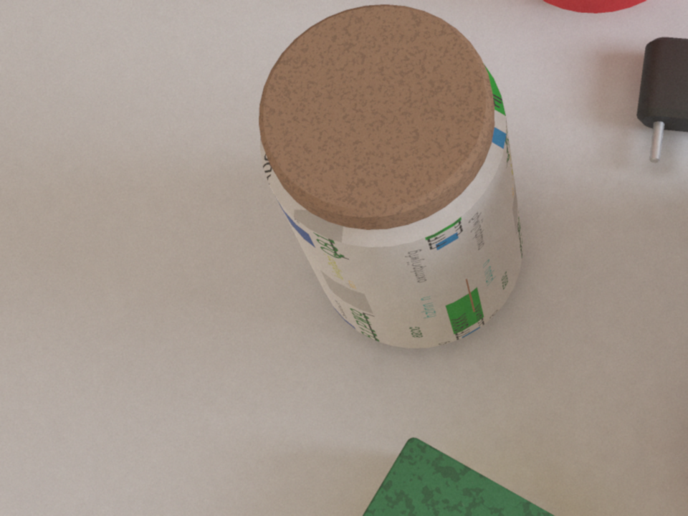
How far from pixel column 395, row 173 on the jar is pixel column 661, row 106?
Around 0.173 m, point to point.

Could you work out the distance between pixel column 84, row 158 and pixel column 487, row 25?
The distance is about 0.188 m.

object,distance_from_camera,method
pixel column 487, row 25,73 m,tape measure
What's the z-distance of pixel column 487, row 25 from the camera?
It looks closer to 0.657 m, so I'd double-check that 73 m.

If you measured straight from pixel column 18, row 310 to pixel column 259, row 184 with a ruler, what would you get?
Around 0.118 m, point to point.

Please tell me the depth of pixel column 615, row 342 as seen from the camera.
0.597 m, roughly.

